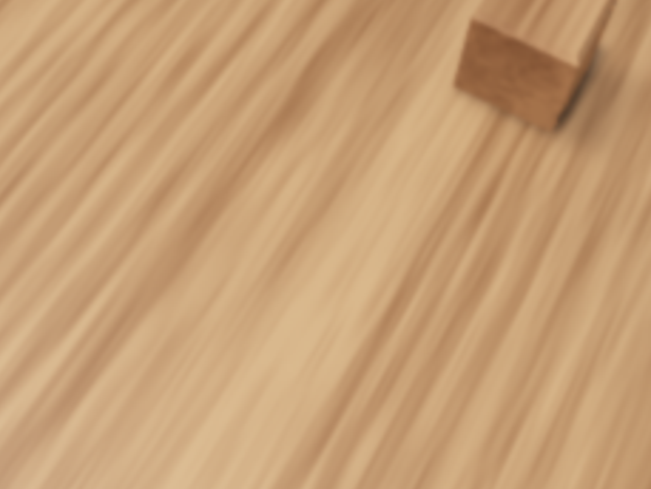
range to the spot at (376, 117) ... 8 in
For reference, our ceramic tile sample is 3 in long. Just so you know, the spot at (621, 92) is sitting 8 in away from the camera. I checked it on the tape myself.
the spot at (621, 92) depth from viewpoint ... 8 in
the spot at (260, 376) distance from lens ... 7 in
